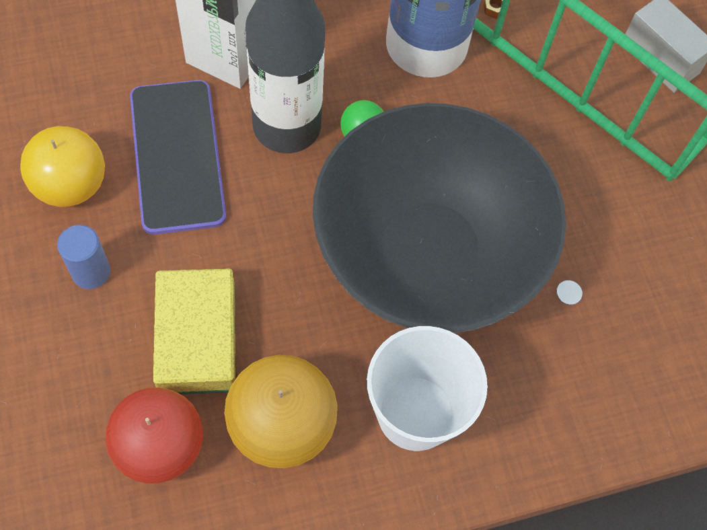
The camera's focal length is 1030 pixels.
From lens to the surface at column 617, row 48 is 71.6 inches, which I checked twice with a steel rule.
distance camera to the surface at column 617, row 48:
71.6 inches
